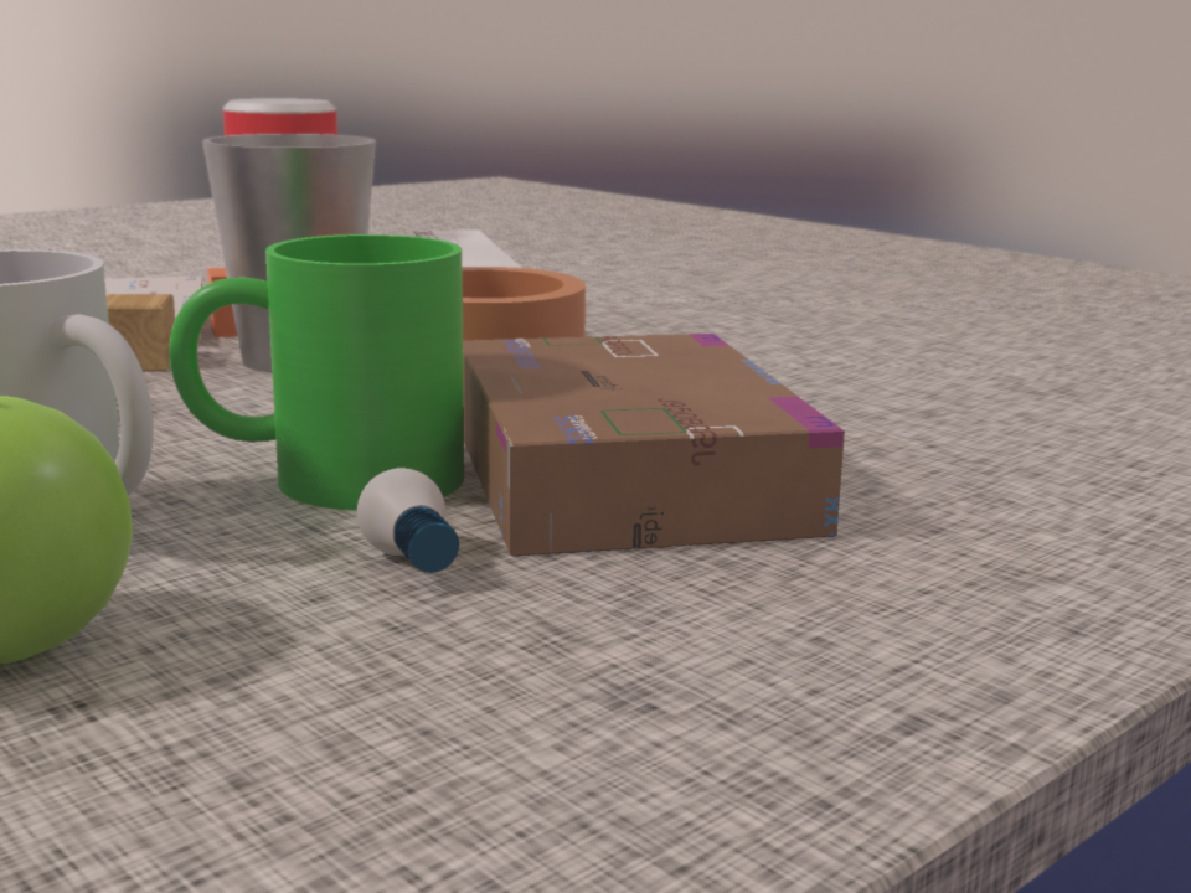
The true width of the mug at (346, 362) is 11 cm.
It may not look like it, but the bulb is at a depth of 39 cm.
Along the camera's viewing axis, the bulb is 39 cm out.
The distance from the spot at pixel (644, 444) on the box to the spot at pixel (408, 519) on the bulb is 7 cm.
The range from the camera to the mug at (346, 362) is 44 cm.
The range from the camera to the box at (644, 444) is 41 cm.
